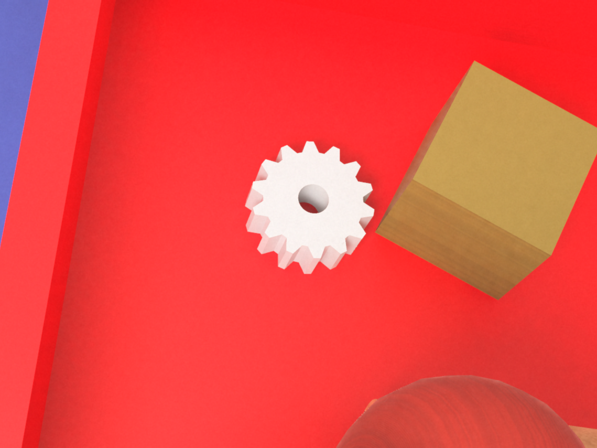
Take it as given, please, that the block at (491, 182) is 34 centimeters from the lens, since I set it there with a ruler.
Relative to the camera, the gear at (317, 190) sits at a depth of 37 centimeters.
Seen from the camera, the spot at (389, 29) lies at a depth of 40 centimeters.
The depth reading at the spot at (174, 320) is 36 centimeters.
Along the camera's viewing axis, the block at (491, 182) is 34 centimeters out.
